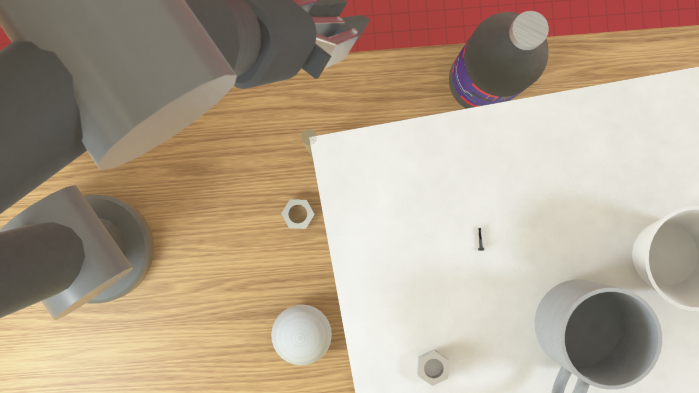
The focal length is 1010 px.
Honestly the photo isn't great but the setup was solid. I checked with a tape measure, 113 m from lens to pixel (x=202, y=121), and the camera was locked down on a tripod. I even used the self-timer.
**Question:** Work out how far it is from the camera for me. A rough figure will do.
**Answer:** About 113 cm, going by the photo. Is 113 m a typo?

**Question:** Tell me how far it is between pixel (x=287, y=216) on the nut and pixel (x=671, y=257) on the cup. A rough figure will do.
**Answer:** It's about 43 cm.

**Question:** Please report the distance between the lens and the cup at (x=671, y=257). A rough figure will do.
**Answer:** Roughly 86 cm from the viewpoint.

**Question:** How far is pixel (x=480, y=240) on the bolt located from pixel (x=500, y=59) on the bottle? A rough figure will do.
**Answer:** Just about 17 cm.

